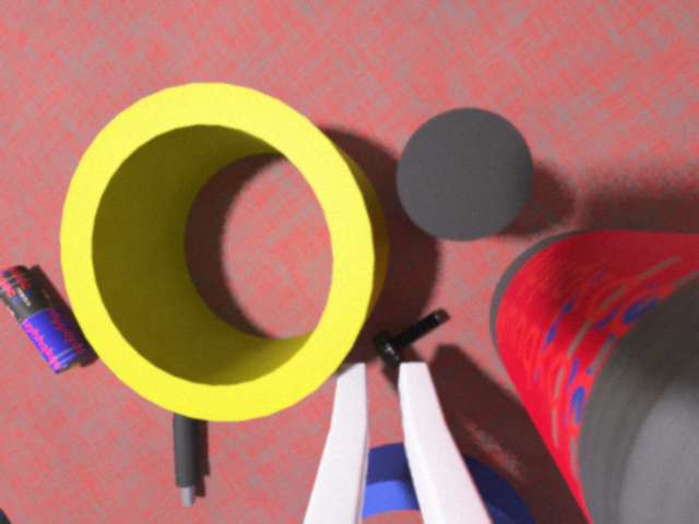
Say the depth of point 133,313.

about 5.2 inches

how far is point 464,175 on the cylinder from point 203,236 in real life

about 4.7 inches

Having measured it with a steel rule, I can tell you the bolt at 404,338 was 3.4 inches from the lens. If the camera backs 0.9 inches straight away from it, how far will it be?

4.3 inches

